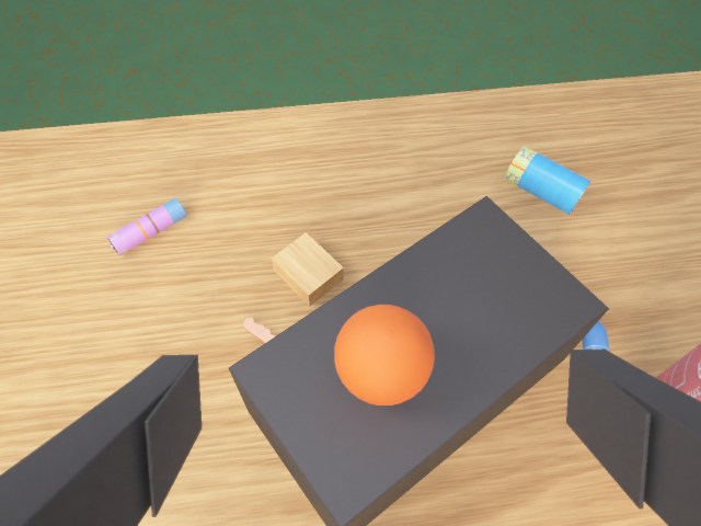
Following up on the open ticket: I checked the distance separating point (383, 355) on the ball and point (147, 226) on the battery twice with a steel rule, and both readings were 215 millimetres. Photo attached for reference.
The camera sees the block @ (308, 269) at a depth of 365 millimetres.
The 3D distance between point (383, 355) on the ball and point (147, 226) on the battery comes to 215 millimetres.
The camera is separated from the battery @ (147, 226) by 382 millimetres.
